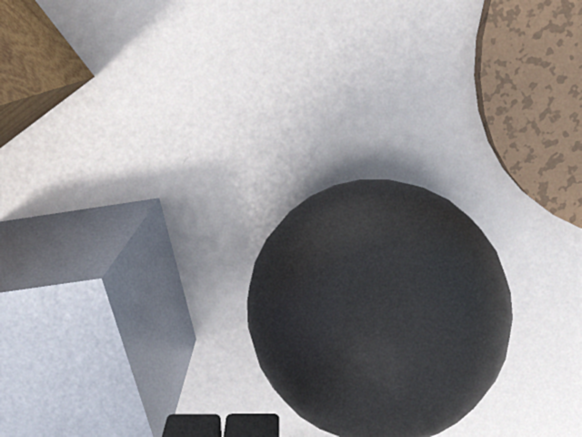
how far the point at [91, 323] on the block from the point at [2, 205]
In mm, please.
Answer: 53 mm
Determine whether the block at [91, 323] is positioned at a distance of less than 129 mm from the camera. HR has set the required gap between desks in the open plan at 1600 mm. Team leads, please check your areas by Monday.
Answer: Yes
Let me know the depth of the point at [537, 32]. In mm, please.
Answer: 103 mm
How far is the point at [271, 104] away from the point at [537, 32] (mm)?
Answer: 56 mm
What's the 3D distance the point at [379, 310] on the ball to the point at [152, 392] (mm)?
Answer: 49 mm
